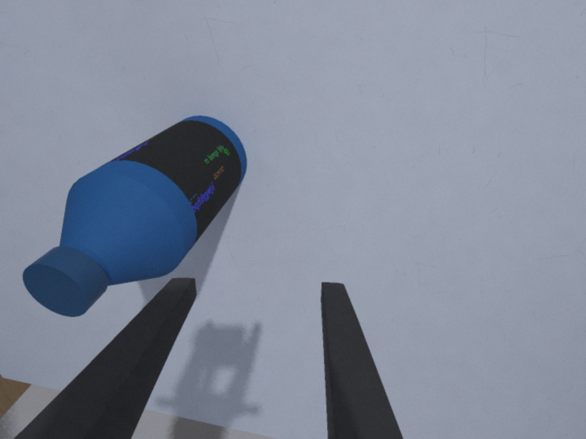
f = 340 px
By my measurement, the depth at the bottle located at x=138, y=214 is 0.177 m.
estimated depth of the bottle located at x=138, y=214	0.177 m.
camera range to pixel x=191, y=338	0.444 m.
